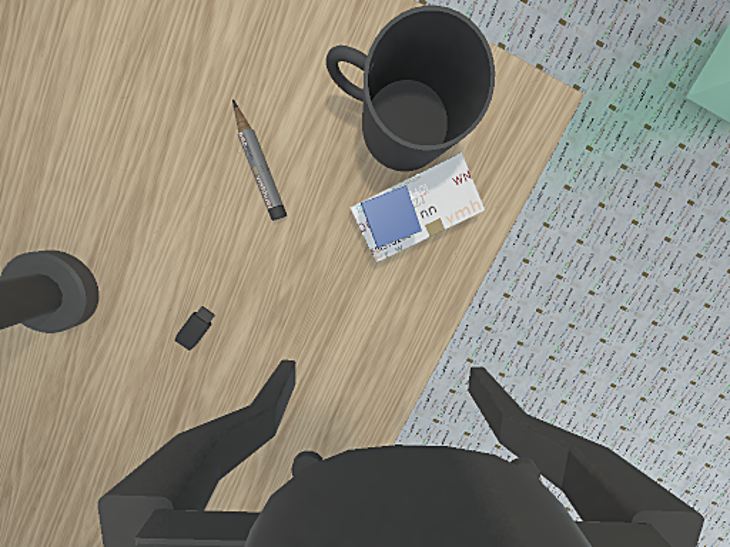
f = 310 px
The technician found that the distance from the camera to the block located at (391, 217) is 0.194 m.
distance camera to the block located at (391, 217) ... 0.194 m
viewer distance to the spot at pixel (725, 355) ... 0.963 m
